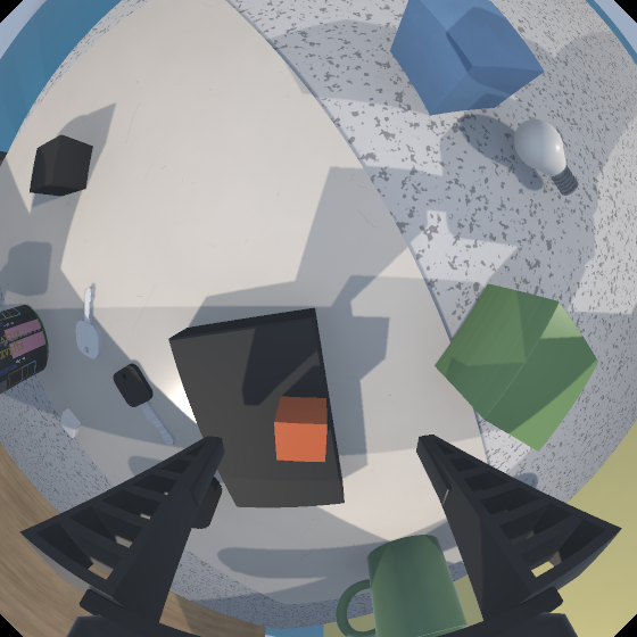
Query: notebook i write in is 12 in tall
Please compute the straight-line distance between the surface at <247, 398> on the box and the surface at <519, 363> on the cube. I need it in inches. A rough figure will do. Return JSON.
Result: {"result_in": 4}
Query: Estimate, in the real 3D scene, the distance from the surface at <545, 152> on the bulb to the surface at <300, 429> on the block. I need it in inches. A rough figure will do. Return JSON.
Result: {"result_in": 7}
